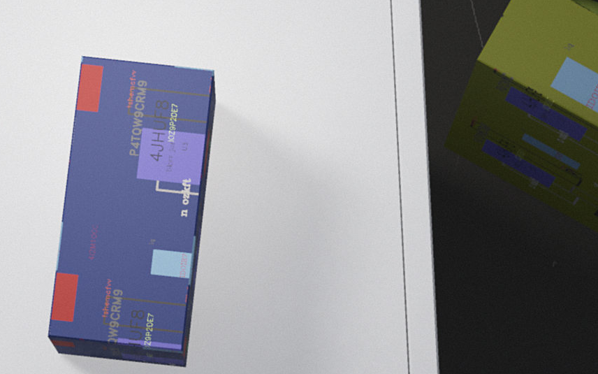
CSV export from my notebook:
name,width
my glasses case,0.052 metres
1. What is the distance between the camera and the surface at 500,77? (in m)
1.6
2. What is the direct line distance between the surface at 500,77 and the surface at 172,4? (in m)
0.3
